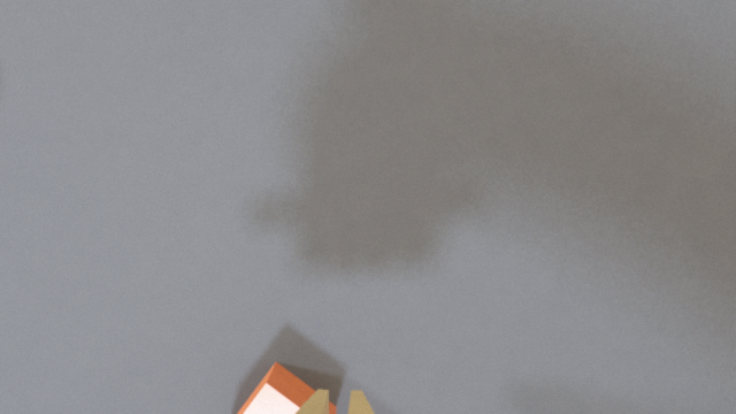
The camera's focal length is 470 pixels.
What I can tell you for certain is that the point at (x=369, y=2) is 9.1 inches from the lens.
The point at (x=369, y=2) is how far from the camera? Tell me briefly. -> Measured from the camera, the point at (x=369, y=2) is 9.1 inches away.
